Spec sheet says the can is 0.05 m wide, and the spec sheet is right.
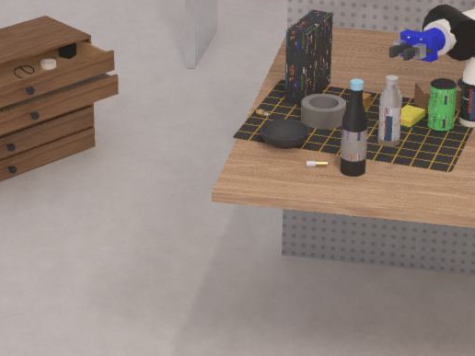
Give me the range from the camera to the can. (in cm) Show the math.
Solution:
Real span ≈ 5.0 cm (as stated)
Edges: (429, 104), (455, 105)
Span in the image = sqrt((455 - 429)^2 + (105 - 104)^2) = 26 px
Focal length ≈ 1460 px
Depth = focal length * real span / span in the image = 1460 * 5.0 / 26 = 280.8 cm
